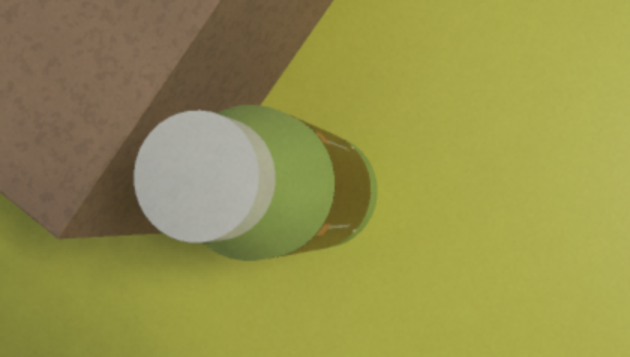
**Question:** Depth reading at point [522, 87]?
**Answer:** 29.7 centimeters

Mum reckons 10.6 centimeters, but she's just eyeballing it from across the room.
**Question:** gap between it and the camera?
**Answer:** 29.7 centimeters

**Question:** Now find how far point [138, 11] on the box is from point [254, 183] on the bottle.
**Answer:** 8.2 centimeters

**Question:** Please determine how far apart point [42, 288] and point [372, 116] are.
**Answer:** 14.9 centimeters

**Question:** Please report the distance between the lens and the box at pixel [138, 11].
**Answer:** 24.3 centimeters

